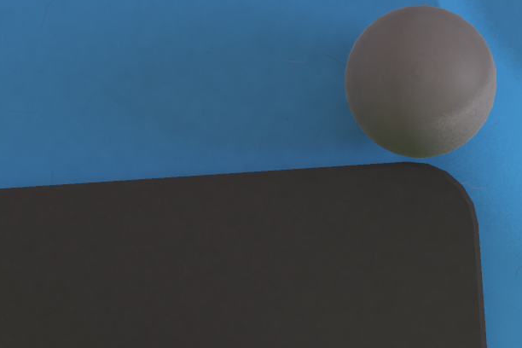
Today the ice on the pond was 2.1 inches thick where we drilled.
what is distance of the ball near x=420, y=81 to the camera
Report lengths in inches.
28.9 inches.

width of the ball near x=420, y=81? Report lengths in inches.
2.2 inches.

